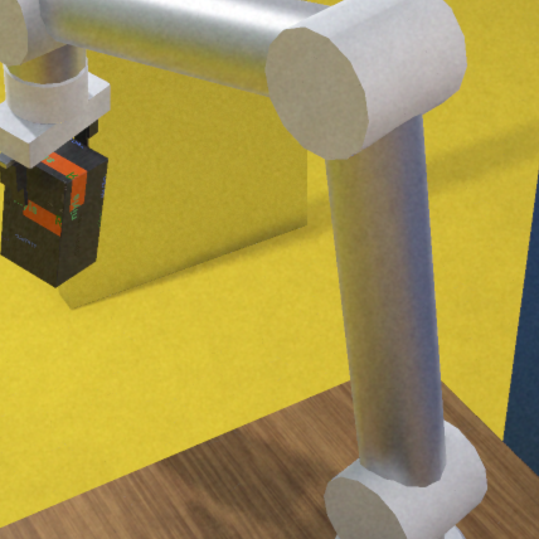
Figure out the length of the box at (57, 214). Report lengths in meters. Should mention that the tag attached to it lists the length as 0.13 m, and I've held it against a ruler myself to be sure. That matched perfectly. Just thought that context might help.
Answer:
0.13 m
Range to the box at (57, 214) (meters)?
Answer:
approx. 1.21 m
